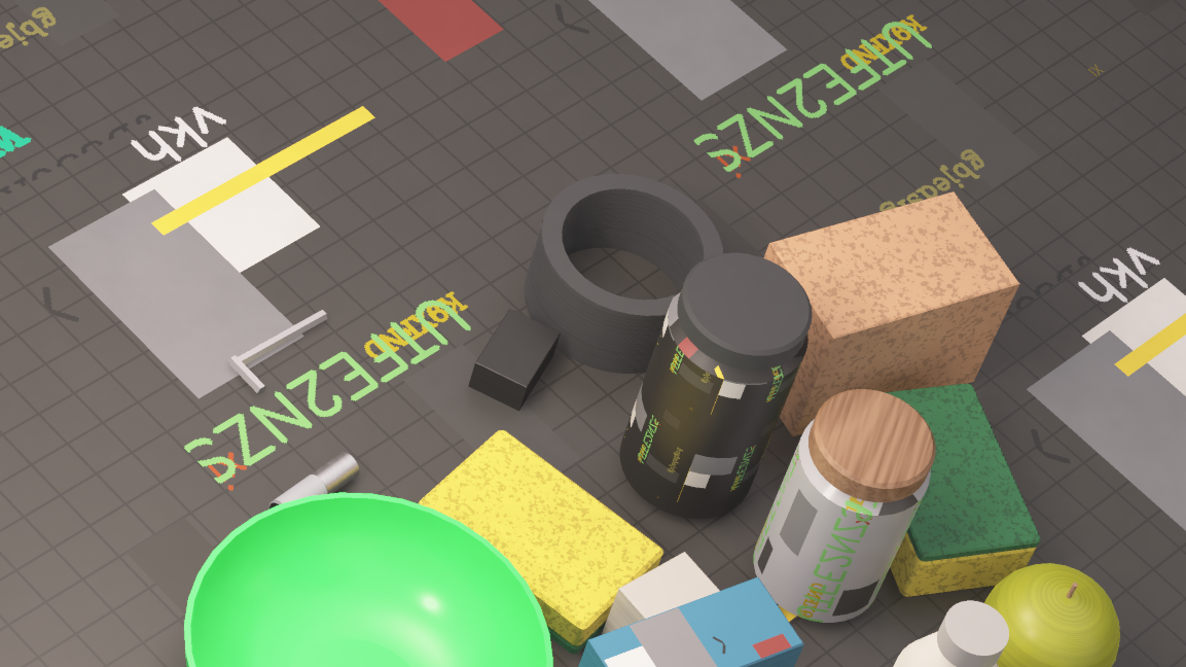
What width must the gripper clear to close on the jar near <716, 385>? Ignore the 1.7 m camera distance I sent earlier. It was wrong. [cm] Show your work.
Distance: about 170.6 cm
Endpoints: (650, 359), (781, 411)
Span in the image = sqrt((781 - 650)^2 + (411 - 359)^2) = 141 px
Focal length: about 3470 px
Physical span = distance * span in the image / focal length = 170.6 * 141 / 3470 = 6.9 cm
